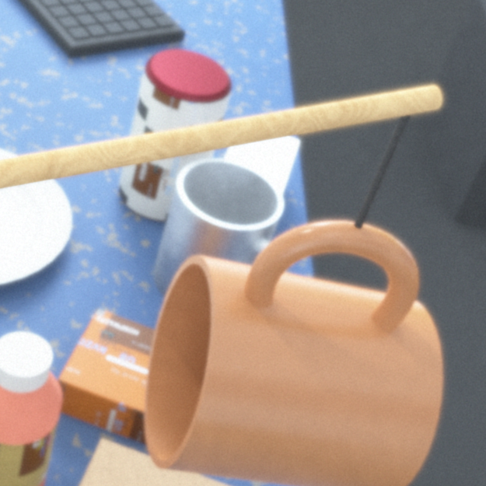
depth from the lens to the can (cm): 73
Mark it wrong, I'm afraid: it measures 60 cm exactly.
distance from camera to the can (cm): 60
